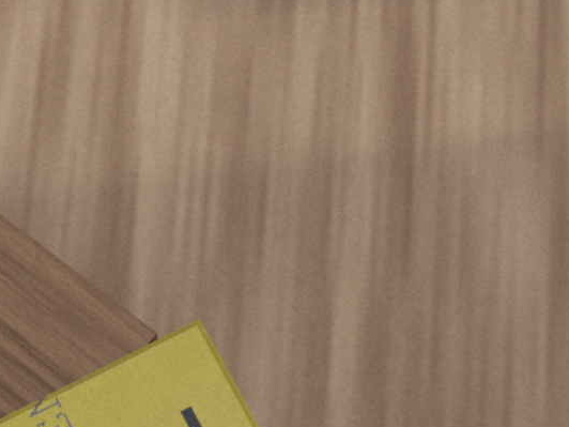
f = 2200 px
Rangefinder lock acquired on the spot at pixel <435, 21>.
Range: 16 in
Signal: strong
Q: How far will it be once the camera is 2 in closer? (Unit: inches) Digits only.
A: 14
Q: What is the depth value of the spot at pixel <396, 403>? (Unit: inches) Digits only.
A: 15
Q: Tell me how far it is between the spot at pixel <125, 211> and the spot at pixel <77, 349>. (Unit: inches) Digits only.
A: 1.5
